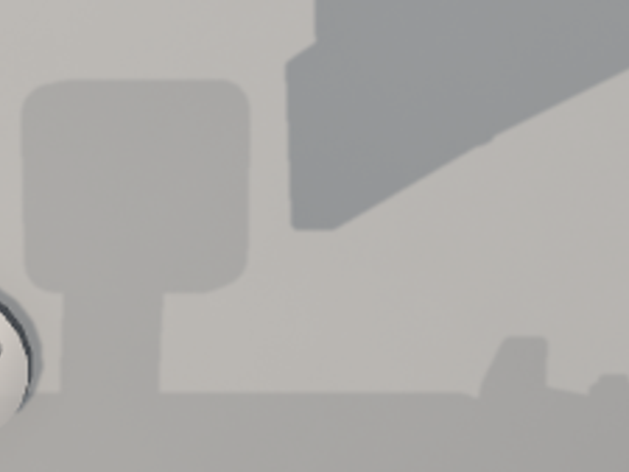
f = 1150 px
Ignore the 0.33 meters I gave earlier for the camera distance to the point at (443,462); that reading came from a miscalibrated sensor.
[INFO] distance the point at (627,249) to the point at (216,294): 0.06 meters.
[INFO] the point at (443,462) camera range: 0.19 meters.
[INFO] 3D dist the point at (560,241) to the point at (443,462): 0.04 meters.
